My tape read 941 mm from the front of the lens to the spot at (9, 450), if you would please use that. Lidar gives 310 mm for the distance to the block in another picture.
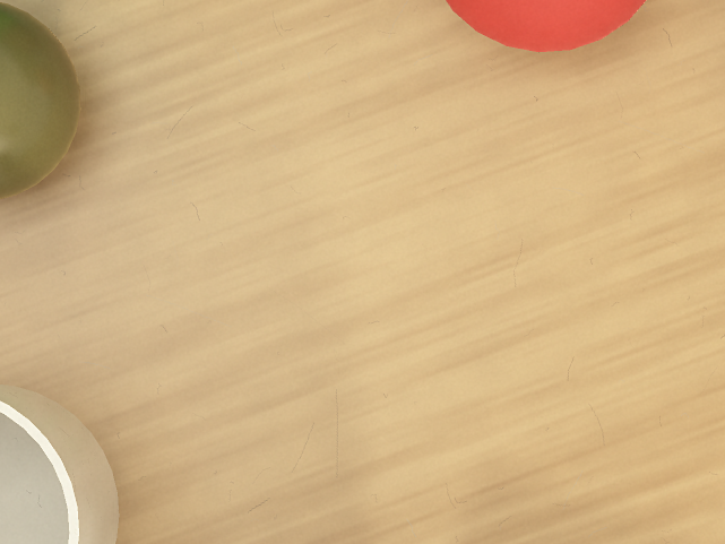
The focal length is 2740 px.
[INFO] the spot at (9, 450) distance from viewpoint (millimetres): 941
